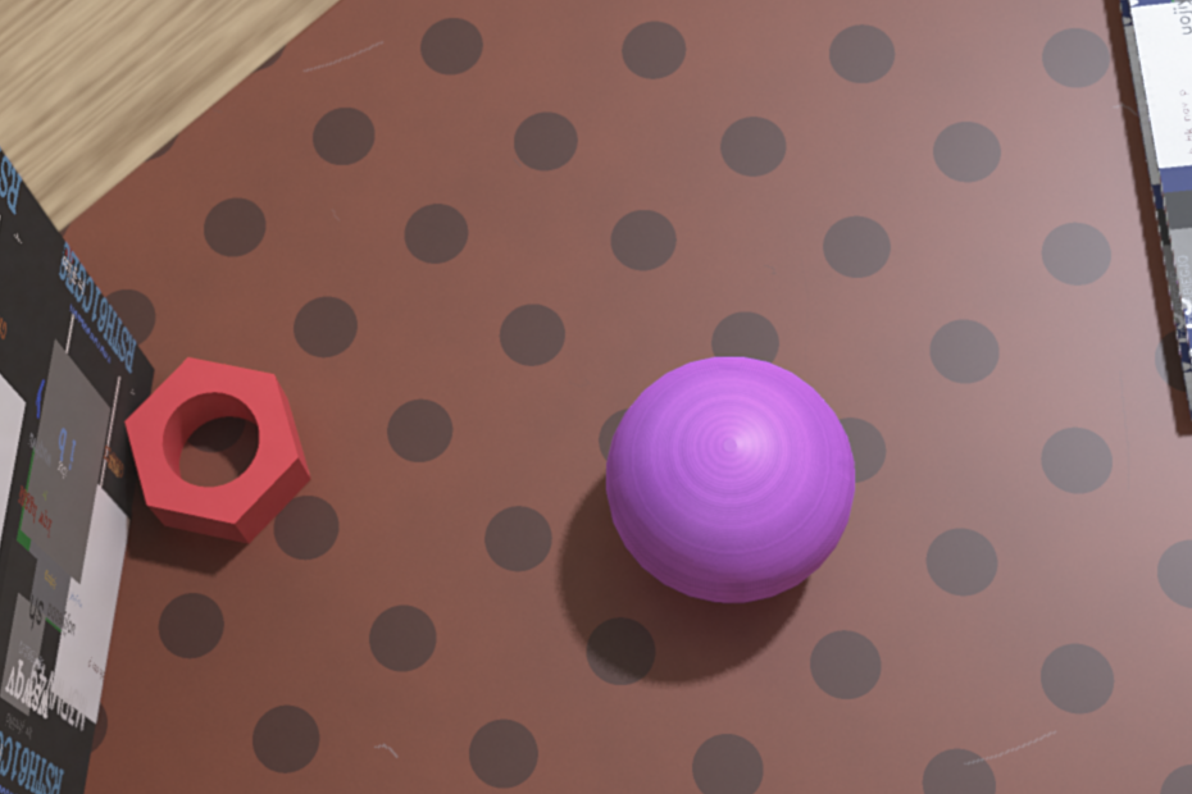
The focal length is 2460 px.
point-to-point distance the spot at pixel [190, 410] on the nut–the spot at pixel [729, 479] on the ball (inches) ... 5.6
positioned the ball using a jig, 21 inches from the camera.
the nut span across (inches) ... 1.7
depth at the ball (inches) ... 21
